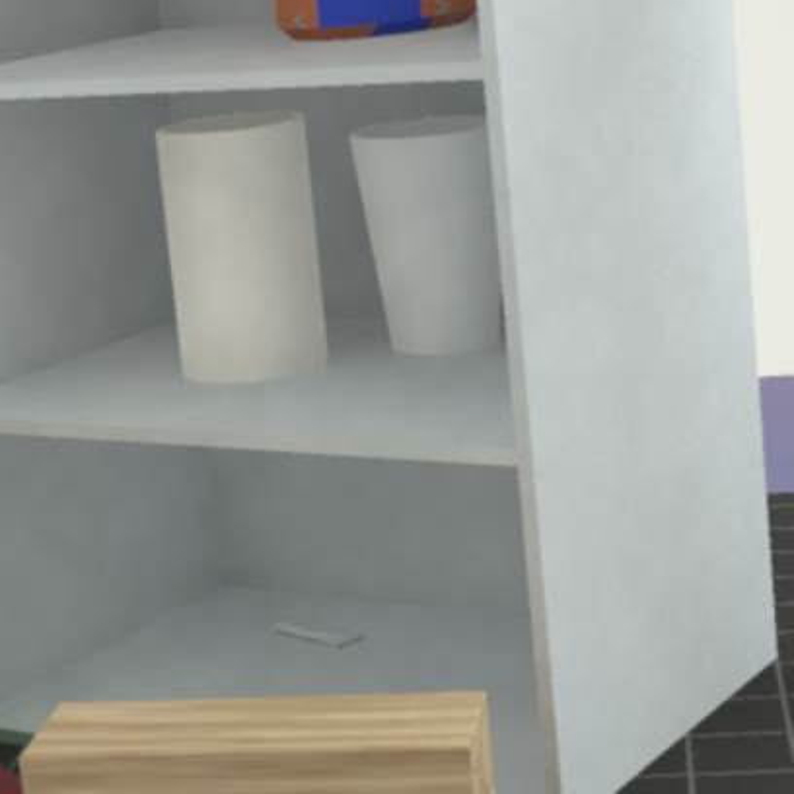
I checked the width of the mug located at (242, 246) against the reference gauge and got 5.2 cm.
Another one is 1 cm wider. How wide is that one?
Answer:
That would be 6.2 cm.
